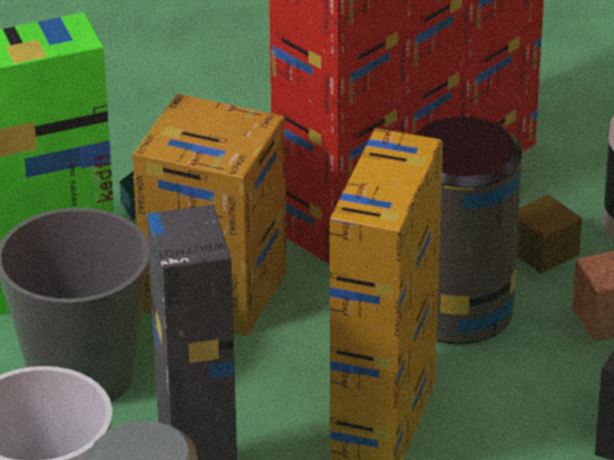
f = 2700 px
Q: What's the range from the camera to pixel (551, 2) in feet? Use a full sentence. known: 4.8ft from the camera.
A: Seen from the camera, pixel (551, 2) lies at a depth of 4.8ft.
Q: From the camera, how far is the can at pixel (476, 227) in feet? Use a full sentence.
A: Along the camera's viewing axis, the can at pixel (476, 227) is 3.9ft out.
